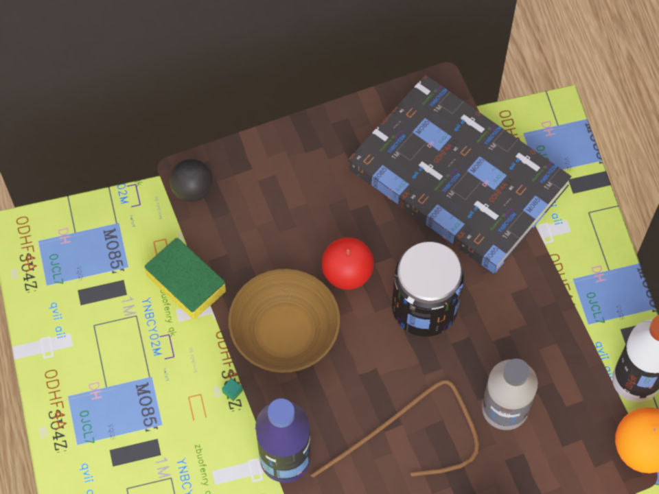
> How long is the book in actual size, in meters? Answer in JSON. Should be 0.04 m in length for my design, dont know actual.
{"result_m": 0.25}
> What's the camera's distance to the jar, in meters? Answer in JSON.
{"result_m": 1.93}
